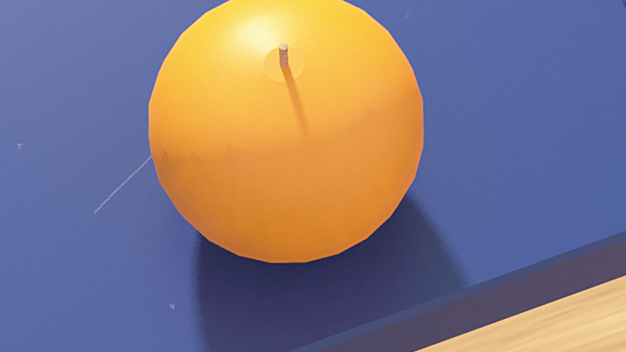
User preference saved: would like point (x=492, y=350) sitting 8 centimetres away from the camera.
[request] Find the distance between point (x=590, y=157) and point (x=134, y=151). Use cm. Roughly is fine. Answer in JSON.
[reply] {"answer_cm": 14}
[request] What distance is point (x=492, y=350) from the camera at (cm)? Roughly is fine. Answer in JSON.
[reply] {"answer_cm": 188}
